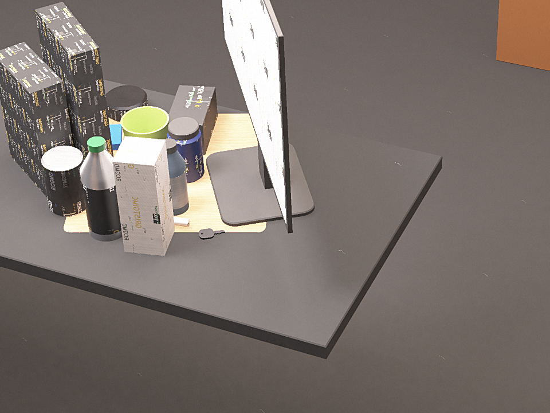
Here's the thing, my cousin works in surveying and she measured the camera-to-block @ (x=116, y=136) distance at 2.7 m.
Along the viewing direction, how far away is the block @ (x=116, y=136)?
2.7 m
